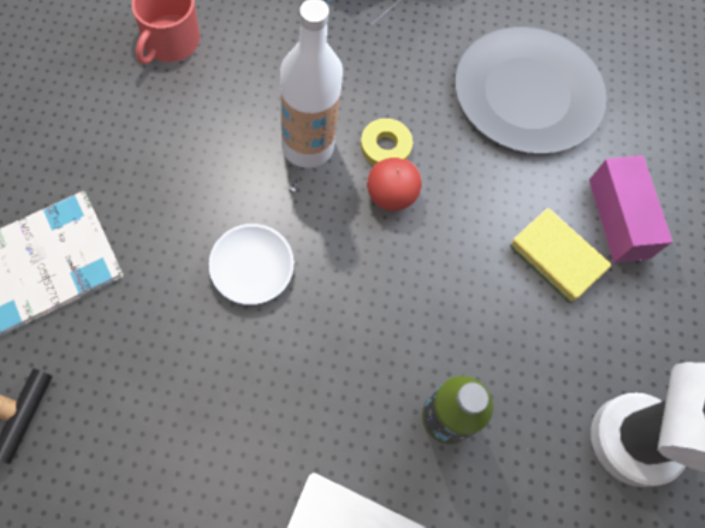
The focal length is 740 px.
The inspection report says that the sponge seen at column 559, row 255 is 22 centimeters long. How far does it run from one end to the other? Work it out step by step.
Physical span ≈ 22.0 cm (given)
No estimate is needed, so the answer is 22.0 cm.
